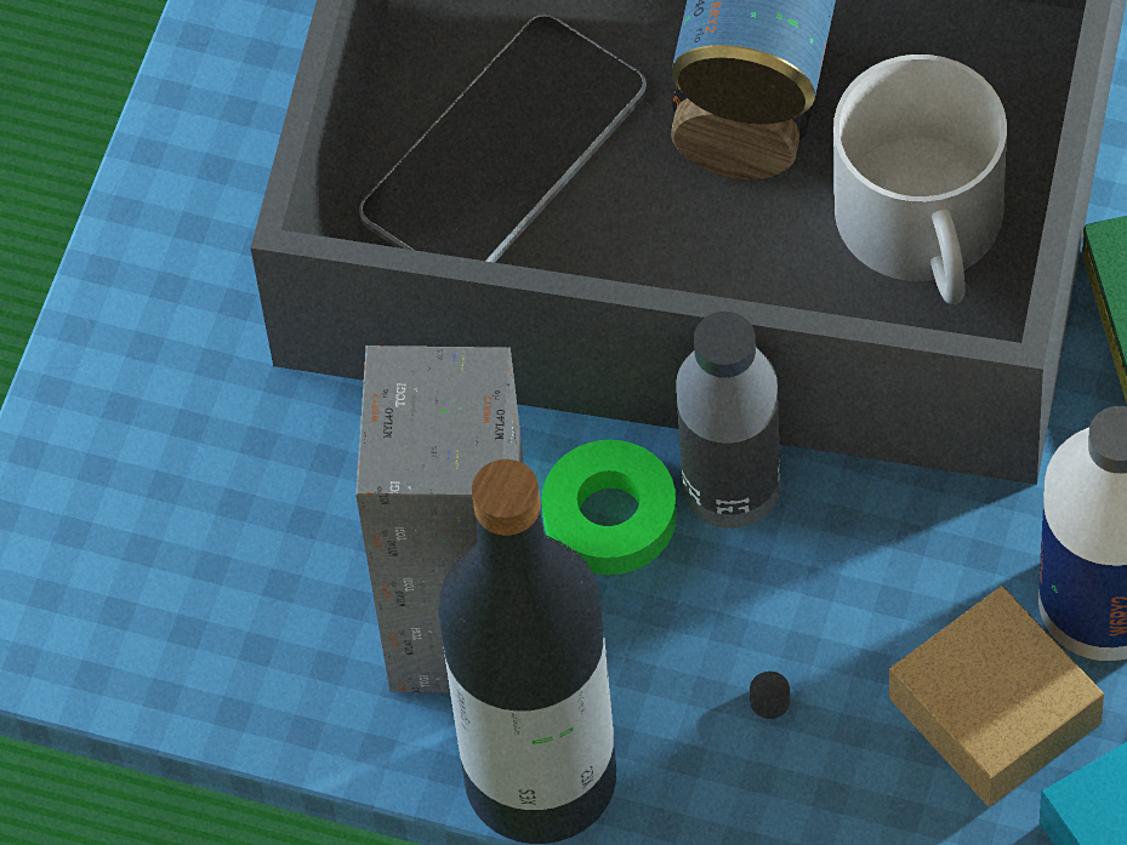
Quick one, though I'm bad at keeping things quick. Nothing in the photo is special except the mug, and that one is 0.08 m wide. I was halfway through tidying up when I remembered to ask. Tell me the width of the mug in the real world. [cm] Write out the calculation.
Actual size = 8.0 cm (as stated)
So the width is 8.0 cm.
